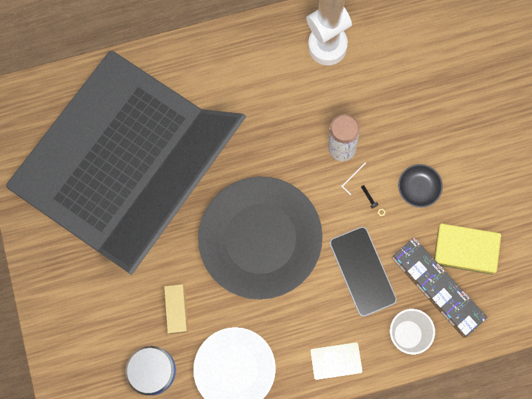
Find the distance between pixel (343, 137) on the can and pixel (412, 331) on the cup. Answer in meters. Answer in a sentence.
It comes to 0.37 metres.
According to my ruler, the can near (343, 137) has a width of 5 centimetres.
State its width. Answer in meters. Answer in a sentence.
I'll go with the given 0.05 metres.
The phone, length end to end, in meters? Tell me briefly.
0.15 metres end to end.
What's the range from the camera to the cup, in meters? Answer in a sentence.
The camera is 1.66 metres from the cup.
